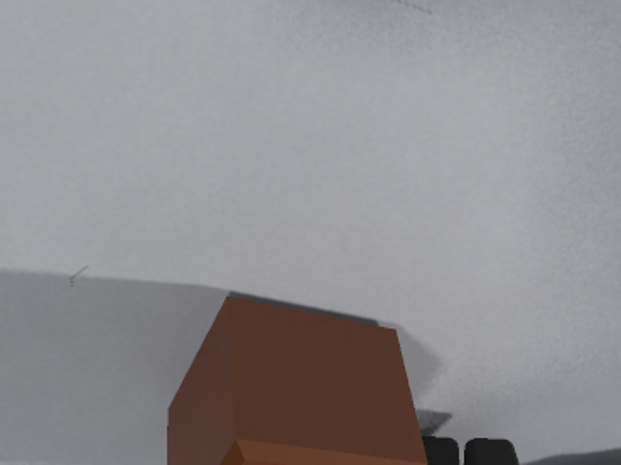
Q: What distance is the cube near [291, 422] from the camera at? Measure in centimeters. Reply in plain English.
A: Seen from the camera, the cube near [291, 422] lies at a depth of 10.4 cm.
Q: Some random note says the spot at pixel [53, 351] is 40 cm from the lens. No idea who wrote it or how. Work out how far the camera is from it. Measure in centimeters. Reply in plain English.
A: The depth at the spot at pixel [53, 351] is 12 cm.
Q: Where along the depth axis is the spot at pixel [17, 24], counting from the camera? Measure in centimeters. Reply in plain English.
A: The depth of the spot at pixel [17, 24] is 8.8 cm.
